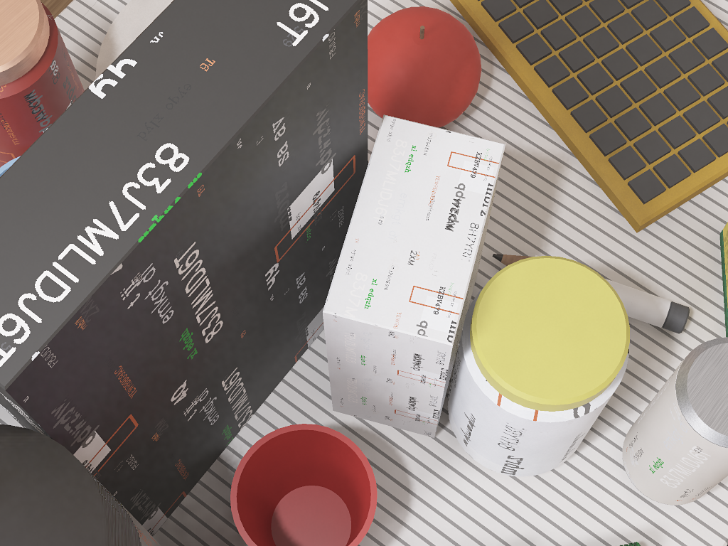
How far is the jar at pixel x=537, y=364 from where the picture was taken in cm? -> About 54.3 centimetres.
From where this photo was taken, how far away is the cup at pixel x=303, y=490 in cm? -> About 65.8 centimetres.
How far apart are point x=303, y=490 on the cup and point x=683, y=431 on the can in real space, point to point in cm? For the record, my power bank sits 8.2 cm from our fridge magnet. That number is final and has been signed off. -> About 21.4 centimetres.
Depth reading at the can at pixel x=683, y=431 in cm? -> About 55.3 centimetres.
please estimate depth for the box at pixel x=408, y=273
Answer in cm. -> About 53.6 centimetres.
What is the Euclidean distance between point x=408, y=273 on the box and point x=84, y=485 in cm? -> About 17.9 centimetres.
